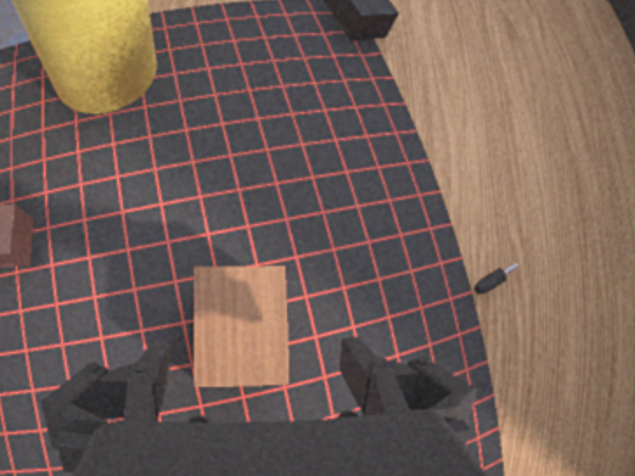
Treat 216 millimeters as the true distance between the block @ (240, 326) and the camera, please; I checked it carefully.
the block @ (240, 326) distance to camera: 216 millimeters
